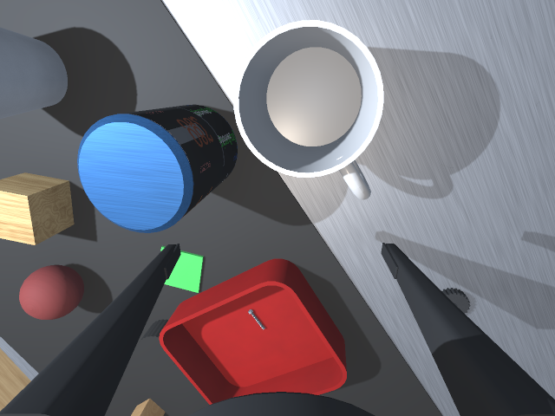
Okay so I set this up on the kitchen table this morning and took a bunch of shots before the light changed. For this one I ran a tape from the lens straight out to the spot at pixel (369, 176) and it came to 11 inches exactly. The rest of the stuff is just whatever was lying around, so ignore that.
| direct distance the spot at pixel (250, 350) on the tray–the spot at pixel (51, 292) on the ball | 8.4 inches |
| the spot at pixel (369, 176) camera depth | 11 inches |
